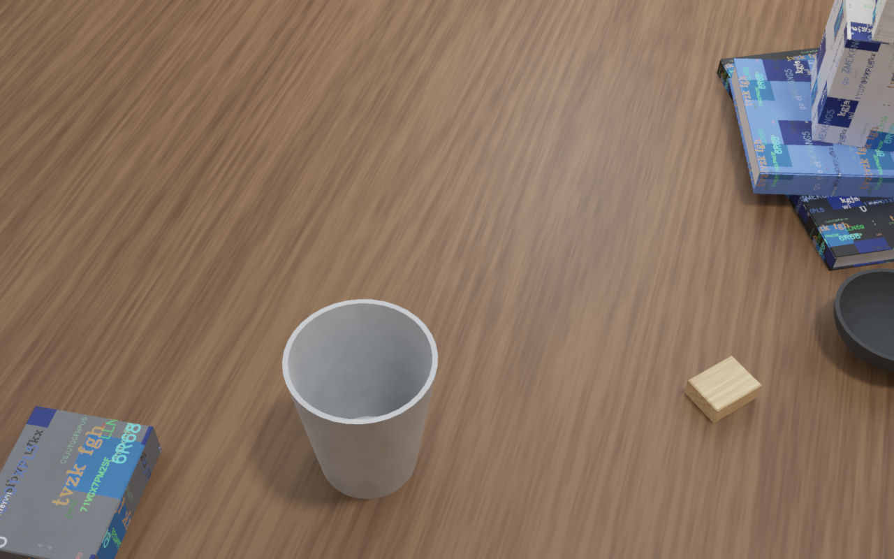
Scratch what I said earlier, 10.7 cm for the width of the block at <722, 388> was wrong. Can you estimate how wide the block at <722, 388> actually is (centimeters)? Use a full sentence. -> The true width of the block at <722, 388> is 4.1 cm.
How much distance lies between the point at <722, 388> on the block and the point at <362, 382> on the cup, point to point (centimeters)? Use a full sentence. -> In the real scene, the point at <722, 388> on the block and the point at <362, 382> on the cup are separated by 23.2 cm, point to point.
